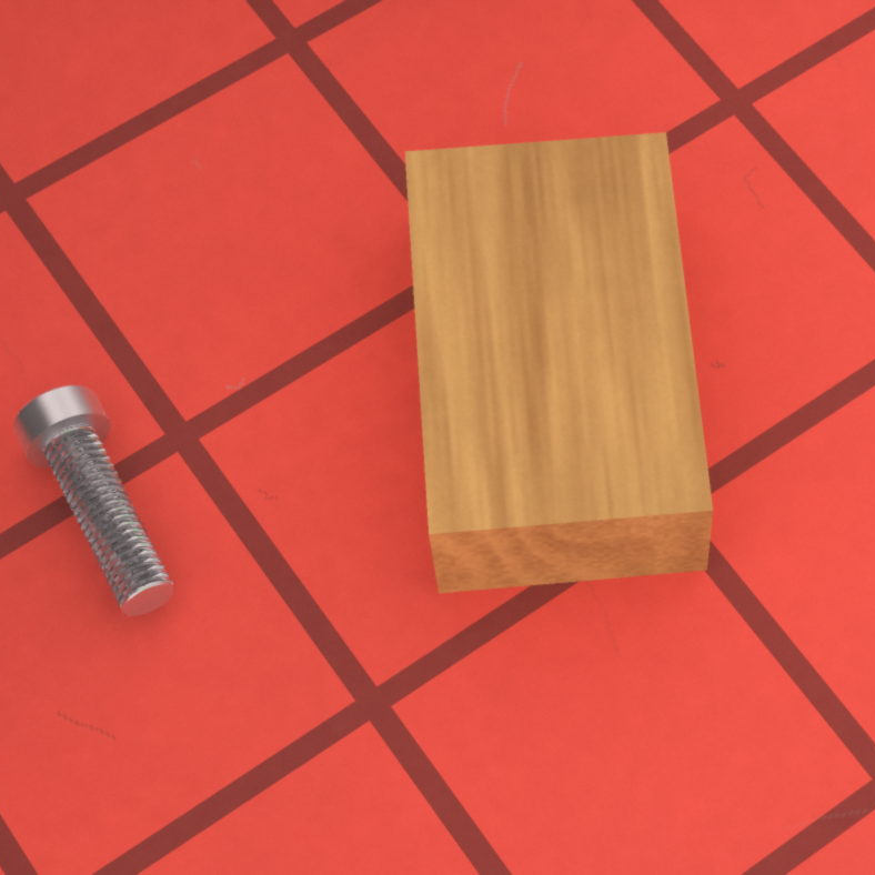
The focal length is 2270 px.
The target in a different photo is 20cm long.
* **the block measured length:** 6.4cm.
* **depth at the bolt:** 31.3cm.
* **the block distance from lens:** 31.2cm.
